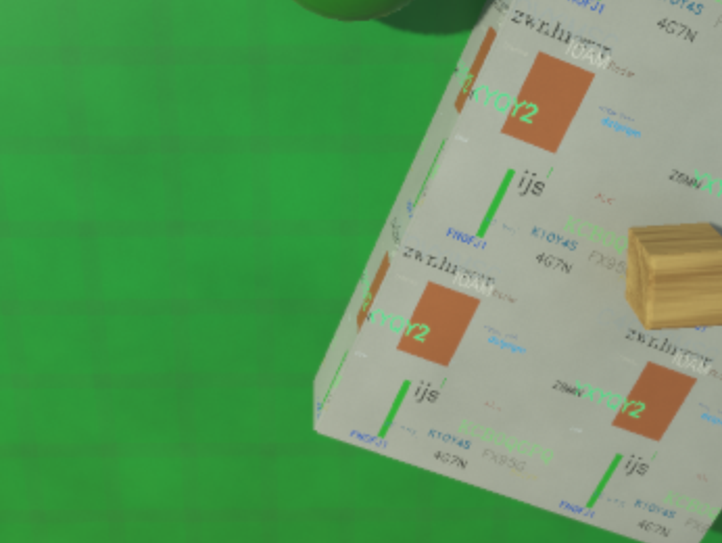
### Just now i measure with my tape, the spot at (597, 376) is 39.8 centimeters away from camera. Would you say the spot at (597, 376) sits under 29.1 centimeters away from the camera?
no

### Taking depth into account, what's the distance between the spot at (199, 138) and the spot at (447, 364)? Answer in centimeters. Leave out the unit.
13

